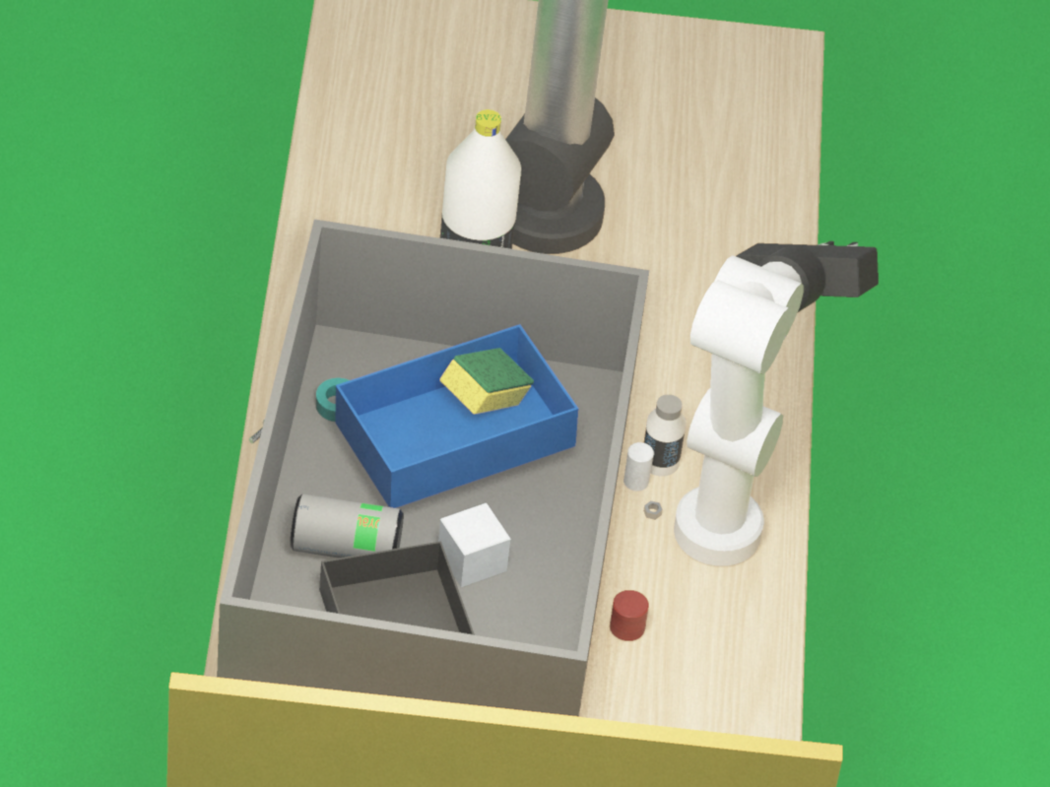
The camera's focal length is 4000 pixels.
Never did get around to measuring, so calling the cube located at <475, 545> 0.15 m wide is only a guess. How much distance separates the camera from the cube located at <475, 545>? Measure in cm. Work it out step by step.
Physical size ≈ 7.2 cm
Endpoints: (446, 554), (506, 533)
Apparent size = √((506 − 446)² + (554 − 533)²) = 64 px
Depth = focal length × physical size ÷ apparent size = 4000 × 7.2 ÷ 64 = 450.0 cm
